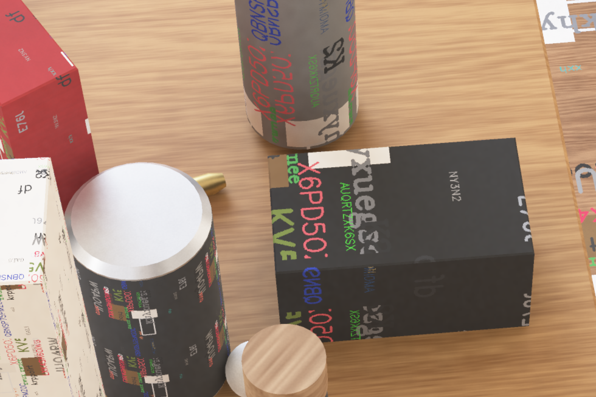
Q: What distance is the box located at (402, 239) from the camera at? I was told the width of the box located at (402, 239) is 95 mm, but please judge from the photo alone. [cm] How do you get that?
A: Real span ~ 12.3 cm
Opposite edges: (274, 250), (530, 231)
Span in the image = sqrt((530 - 274)**2 + (250 - 231)**2) = 257 px
Focal length ~ 2000 px
Distance from the camera = focal length * real span / span in the image = 2000 * 12.3 / 257 = 95.7 cm
